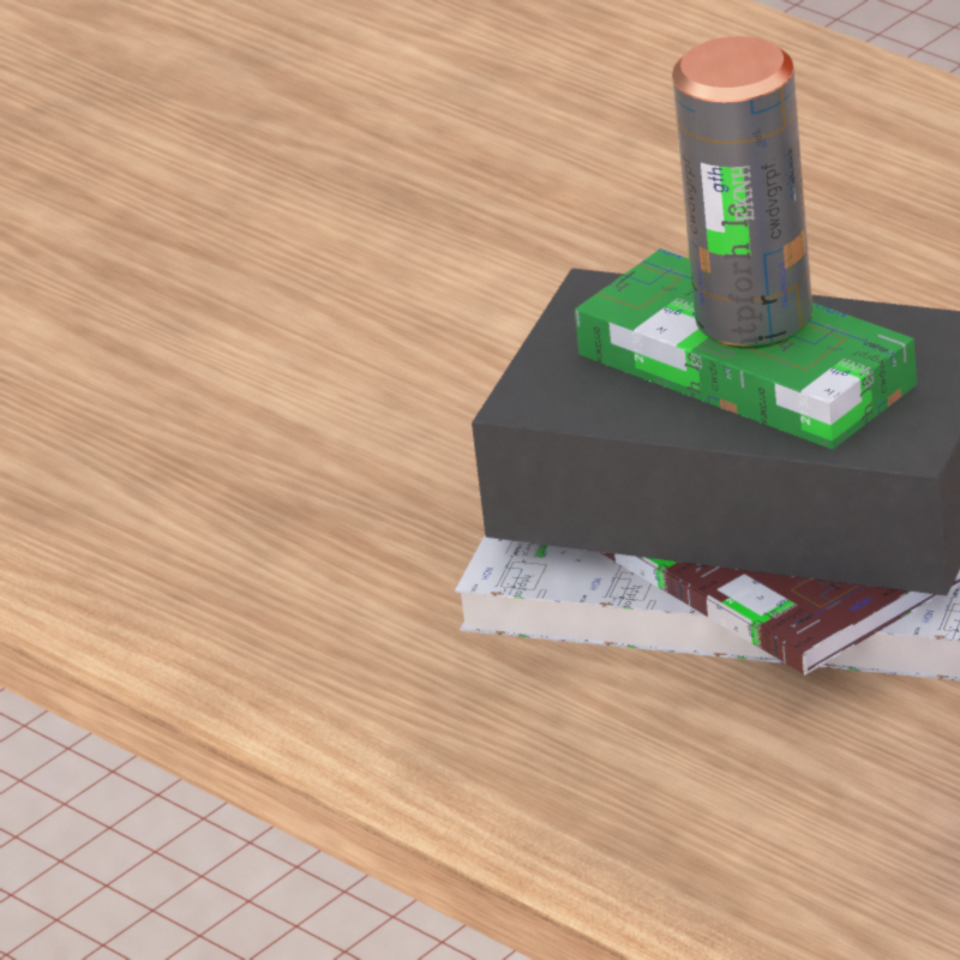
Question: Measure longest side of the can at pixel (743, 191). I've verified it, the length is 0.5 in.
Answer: Roughly 0.5 feet. The 0.5 in figure must have the wrong number or unit.

